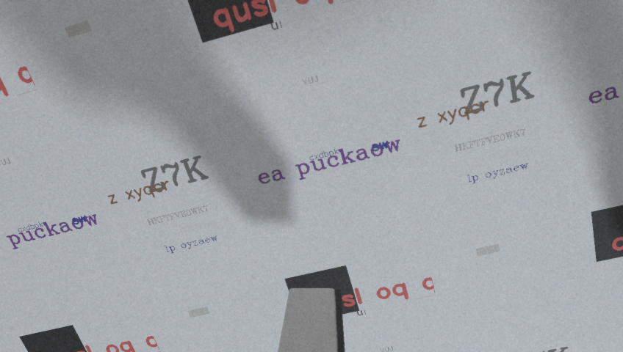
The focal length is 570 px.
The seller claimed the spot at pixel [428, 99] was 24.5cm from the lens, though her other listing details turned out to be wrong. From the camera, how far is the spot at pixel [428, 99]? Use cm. 11.9 cm
